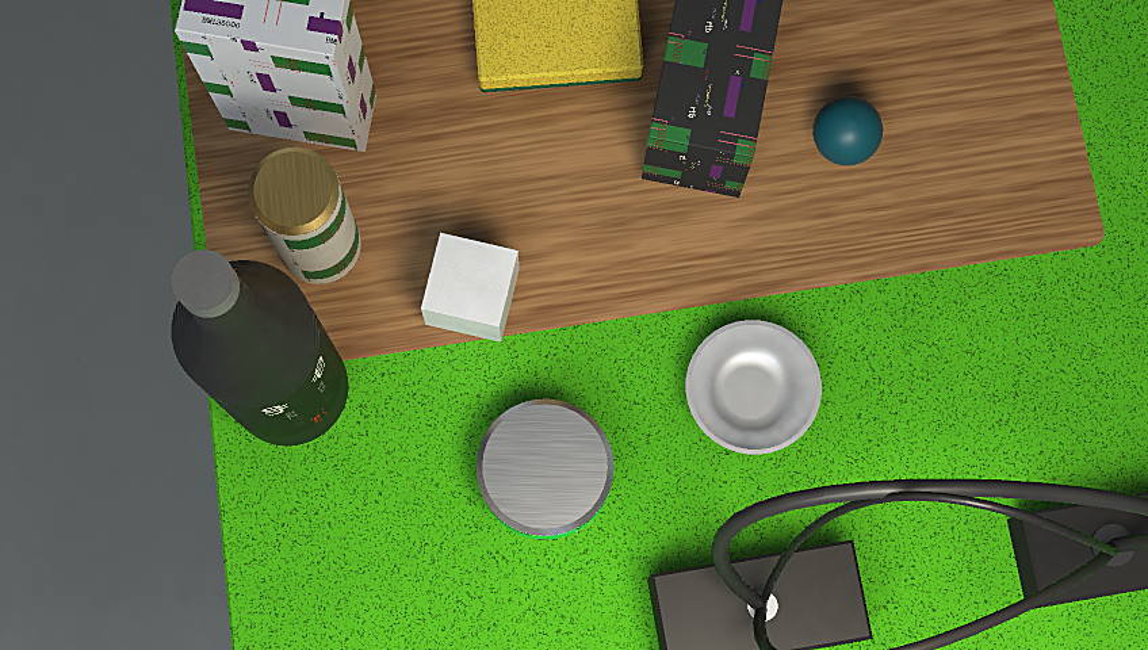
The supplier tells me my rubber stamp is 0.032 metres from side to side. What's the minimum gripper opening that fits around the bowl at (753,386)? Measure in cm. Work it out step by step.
Depth ≈ 117.7 cm
Opposite edges: (687, 380), (821, 393)
Apparent size = √((821 - 687)² + (393 - 380)²) = 135 px
Focal length ≈ 1870 px
Actual size = depth × apparent size / focal length = 117.7 × 135 / 1870 = 8.5 cm
